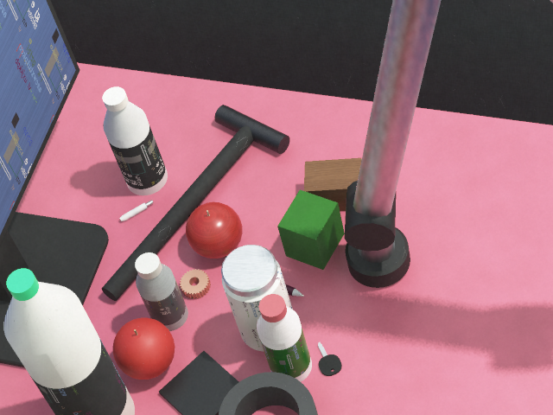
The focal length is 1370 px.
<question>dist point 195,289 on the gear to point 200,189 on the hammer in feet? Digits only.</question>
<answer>0.5</answer>
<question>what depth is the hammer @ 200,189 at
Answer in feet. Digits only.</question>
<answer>5.9</answer>
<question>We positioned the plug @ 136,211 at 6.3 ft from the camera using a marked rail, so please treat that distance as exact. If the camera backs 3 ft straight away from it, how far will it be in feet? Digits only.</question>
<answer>9.3</answer>
